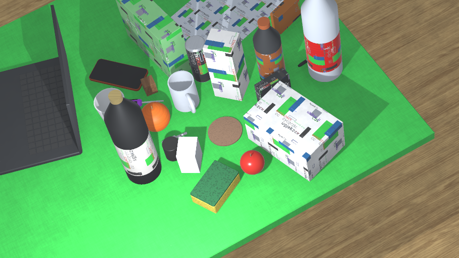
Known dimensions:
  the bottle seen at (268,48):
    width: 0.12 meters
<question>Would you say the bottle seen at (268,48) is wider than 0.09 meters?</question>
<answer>Yes.</answer>
